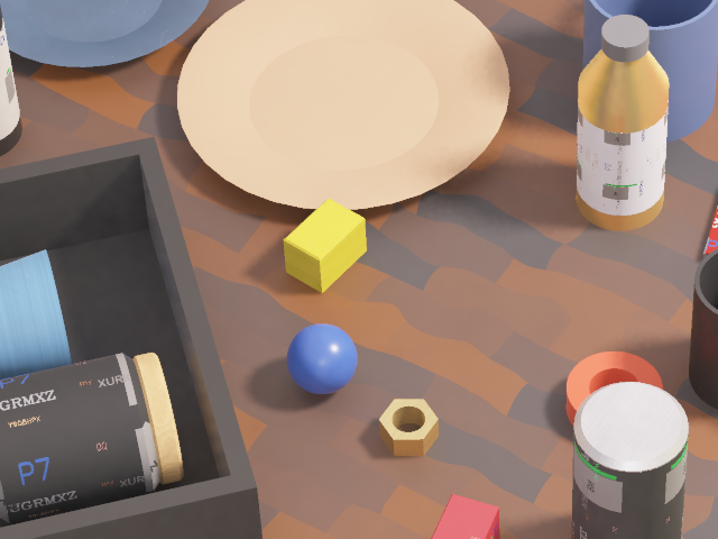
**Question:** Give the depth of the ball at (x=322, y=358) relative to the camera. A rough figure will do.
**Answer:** I'd say 187 centimetres.

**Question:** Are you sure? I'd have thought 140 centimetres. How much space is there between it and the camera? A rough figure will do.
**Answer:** Roughly 187 centimetres.

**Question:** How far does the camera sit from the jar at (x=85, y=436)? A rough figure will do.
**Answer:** 179 centimetres or so.

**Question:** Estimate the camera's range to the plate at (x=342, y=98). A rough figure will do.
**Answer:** Depth: 208 centimetres.

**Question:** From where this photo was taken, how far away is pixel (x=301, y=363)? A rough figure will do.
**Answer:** Its depth is about 188 centimetres.

